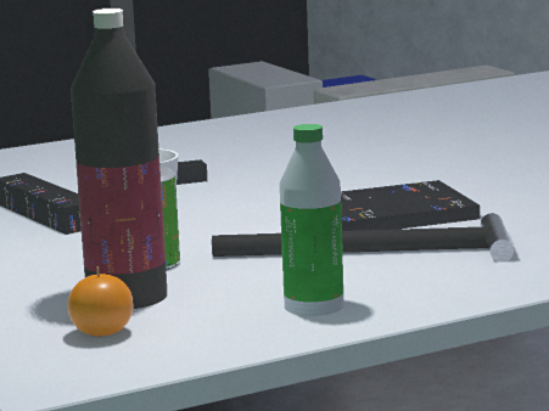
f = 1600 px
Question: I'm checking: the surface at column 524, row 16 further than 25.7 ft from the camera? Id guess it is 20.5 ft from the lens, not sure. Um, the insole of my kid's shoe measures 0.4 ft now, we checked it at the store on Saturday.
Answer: No

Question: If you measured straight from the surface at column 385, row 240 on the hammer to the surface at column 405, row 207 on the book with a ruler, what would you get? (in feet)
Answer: ~0.4 ft

